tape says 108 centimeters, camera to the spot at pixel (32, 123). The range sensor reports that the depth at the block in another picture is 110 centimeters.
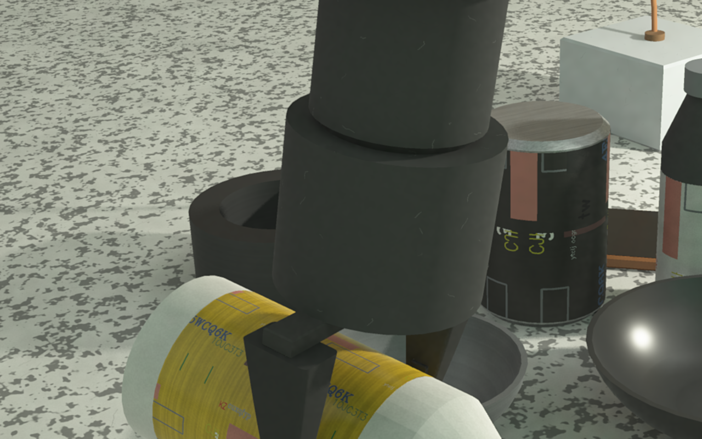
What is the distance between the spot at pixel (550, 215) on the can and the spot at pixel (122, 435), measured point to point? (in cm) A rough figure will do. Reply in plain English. It comes to 25 centimeters.
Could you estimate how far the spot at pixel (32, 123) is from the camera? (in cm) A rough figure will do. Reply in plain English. 108 centimeters from the camera.
